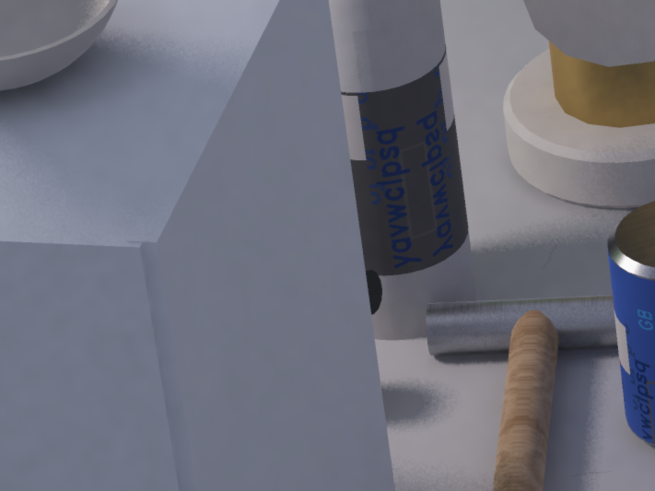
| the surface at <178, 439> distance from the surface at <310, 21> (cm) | 24 |
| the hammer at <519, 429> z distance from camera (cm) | 283 |
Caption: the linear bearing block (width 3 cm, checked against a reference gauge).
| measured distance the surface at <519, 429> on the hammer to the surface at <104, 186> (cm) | 48 |
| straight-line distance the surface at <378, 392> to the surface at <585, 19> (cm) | 35 |
